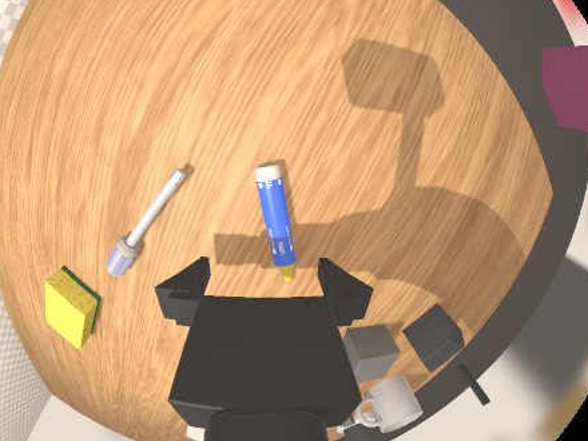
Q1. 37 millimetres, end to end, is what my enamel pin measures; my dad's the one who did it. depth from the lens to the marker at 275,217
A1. Looks like 155 millimetres.

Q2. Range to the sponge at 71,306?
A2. 139 millimetres or so.

